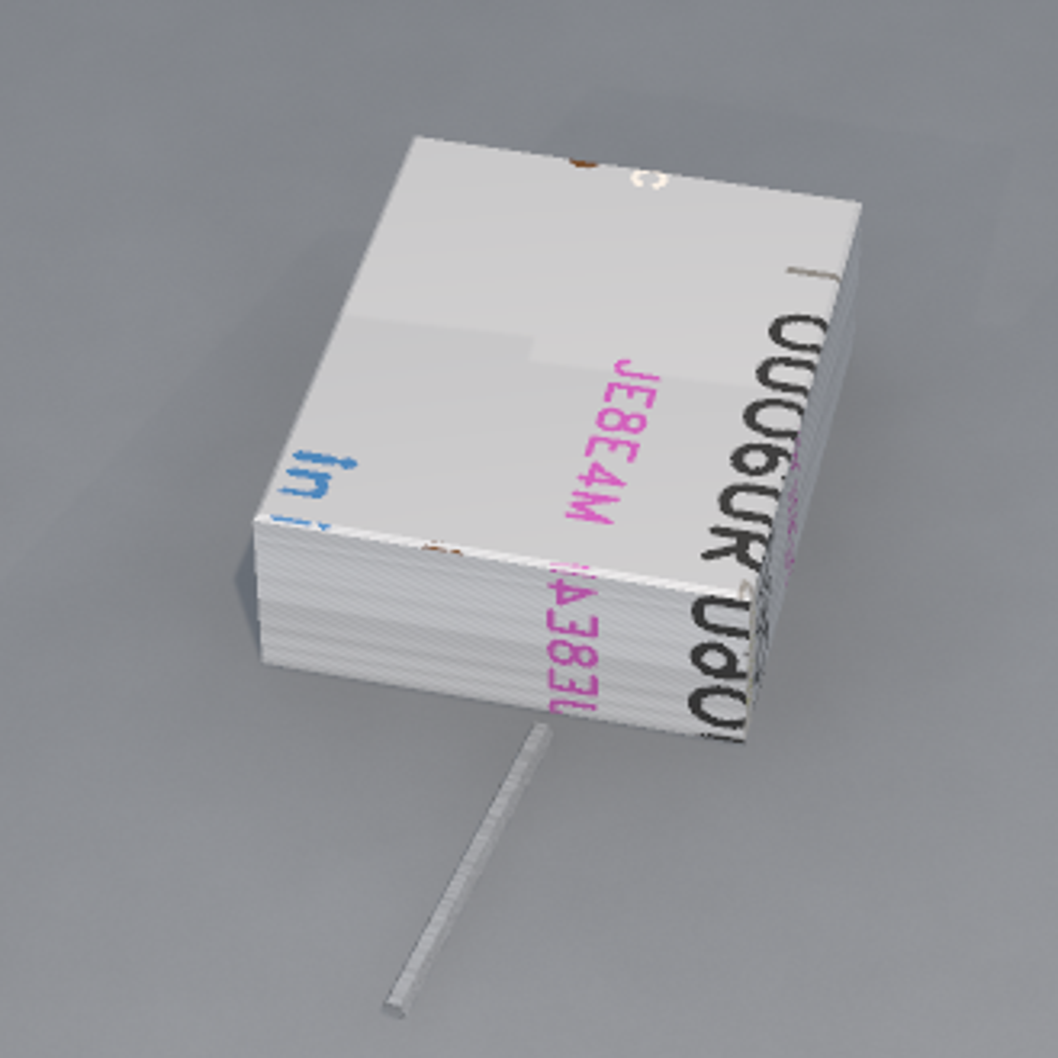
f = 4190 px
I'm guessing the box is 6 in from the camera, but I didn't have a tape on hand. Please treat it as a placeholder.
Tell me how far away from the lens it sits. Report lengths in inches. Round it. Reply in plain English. 23 in or so.
